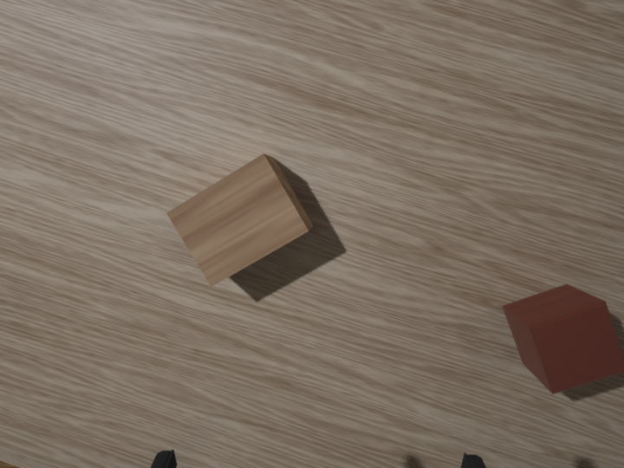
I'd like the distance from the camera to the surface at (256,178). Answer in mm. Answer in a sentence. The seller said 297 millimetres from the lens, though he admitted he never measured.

The range from the camera to the surface at (256,178) is 206 millimetres.

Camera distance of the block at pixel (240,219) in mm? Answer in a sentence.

Measured from the camera, the block at pixel (240,219) is 209 millimetres away.

